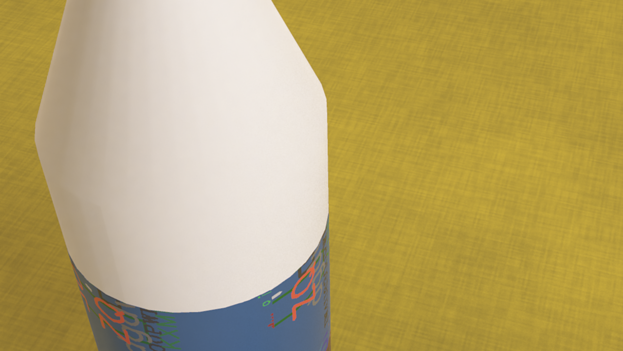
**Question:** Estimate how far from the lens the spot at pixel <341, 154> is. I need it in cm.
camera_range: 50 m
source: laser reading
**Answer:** Roughly 50 cm. The 50 m figure must have the wrong number or unit.

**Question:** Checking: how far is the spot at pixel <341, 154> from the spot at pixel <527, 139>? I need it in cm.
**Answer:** About 10 cm.

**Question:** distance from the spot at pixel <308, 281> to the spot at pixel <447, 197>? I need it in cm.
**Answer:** That's roughly 23 cm.

